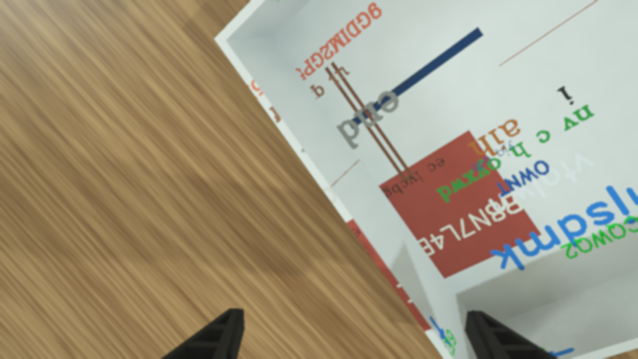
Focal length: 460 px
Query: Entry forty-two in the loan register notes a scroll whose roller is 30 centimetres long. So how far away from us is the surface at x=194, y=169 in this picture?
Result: 21.8 centimetres.
